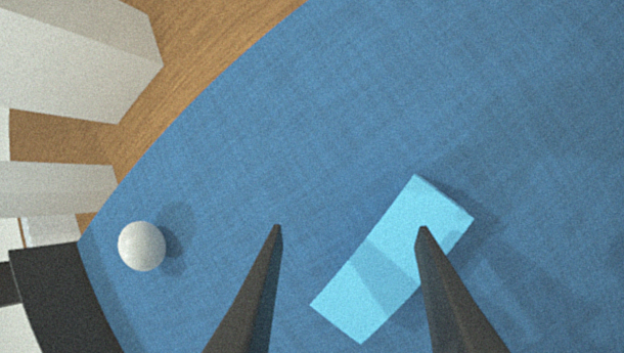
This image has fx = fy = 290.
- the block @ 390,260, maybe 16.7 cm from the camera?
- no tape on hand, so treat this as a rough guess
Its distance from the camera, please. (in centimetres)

16.5 centimetres

